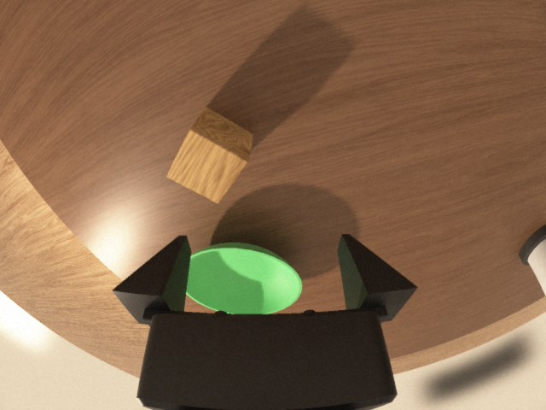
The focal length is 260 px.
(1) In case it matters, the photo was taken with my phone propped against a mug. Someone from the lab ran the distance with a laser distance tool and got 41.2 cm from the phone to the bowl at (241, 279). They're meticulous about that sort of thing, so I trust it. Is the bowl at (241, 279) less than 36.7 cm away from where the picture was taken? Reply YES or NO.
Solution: NO
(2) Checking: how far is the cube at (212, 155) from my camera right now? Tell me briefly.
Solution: The range from the camera to the cube at (212, 155) is 21 cm.
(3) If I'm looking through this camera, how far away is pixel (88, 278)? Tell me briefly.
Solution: Seen from the camera, pixel (88, 278) lies at a depth of 190.4 cm.
